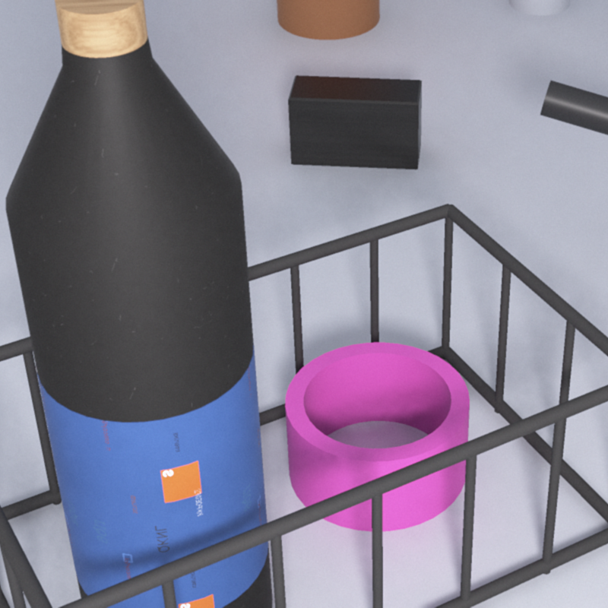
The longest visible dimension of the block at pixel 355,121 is 0.092 m.
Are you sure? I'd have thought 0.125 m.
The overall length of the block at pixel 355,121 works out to 0.092 m.
